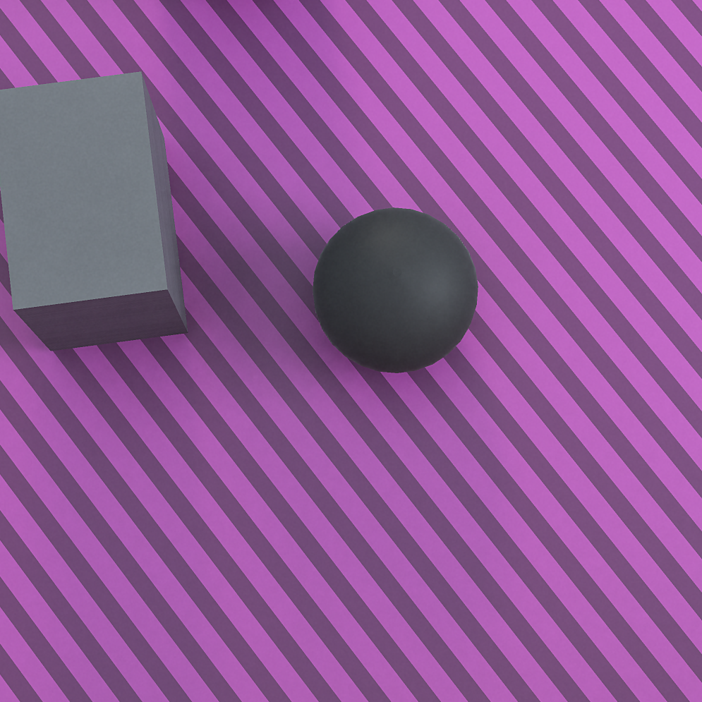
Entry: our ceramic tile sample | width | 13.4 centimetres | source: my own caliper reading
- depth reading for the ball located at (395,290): 45.9 centimetres
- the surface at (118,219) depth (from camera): 44.8 centimetres
